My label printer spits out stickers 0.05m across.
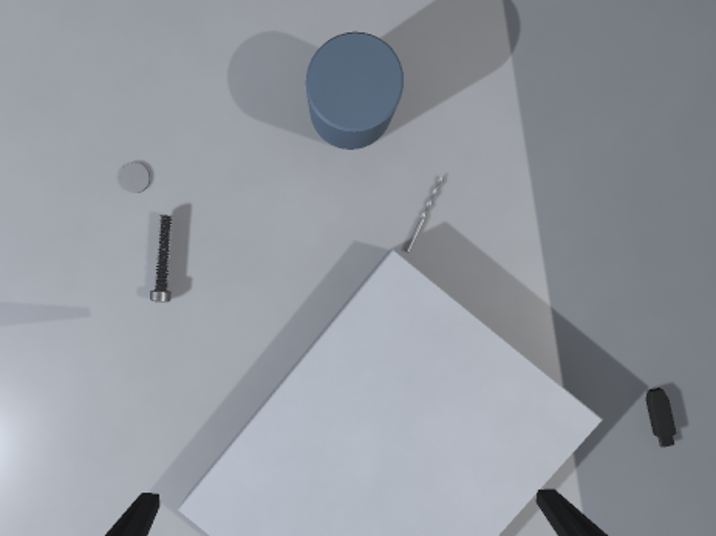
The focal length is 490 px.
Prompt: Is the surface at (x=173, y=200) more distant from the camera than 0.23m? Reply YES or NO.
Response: YES.

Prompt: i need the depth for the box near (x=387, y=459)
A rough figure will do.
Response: Approx. 0.29m.

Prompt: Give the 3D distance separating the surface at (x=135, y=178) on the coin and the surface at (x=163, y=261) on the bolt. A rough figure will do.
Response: Approx. 0.06m.

